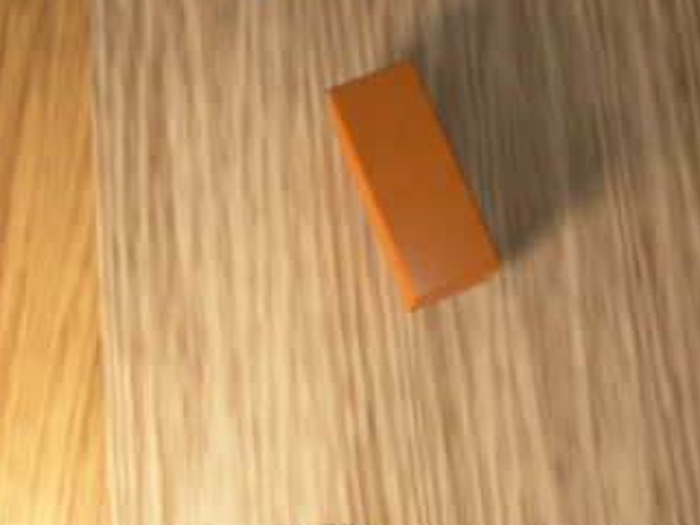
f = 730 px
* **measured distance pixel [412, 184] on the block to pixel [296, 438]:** 157mm
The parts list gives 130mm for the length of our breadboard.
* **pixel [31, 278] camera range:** 434mm
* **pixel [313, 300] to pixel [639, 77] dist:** 240mm
